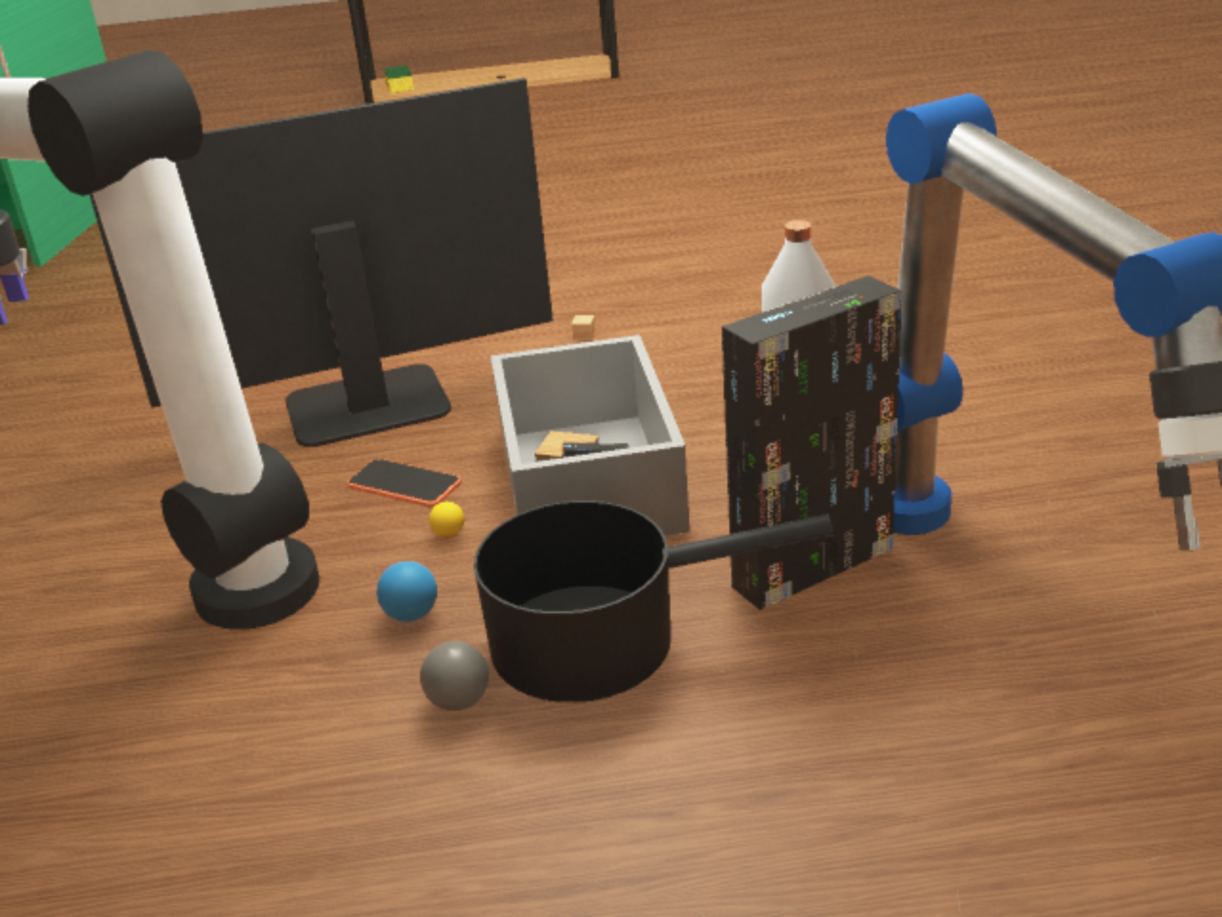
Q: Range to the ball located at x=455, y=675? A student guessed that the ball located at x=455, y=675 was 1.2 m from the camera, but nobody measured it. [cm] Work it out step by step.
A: Physical span ~ 6.6 cm
Edge pixels: (421, 676), (487, 676)
Span in pixels = 487 - 421 = 66 px
Focal length ~ 1350 px
Depth = focal length * physical span / span in pixels = 1350 * 6.6 / 66 = 135.0 cm
